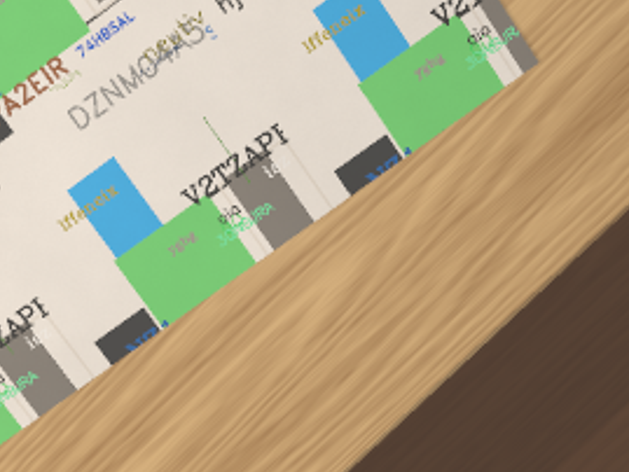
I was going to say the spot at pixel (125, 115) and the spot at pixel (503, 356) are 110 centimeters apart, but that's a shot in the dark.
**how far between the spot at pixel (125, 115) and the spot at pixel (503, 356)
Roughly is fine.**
97 centimeters

